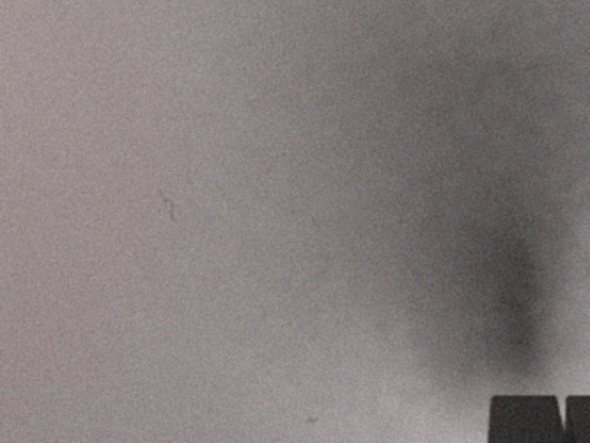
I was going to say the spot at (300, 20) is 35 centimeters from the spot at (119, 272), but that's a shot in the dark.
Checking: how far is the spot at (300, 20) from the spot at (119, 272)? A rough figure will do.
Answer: about 4 centimeters
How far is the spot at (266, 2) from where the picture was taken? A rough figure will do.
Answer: about 12 centimeters
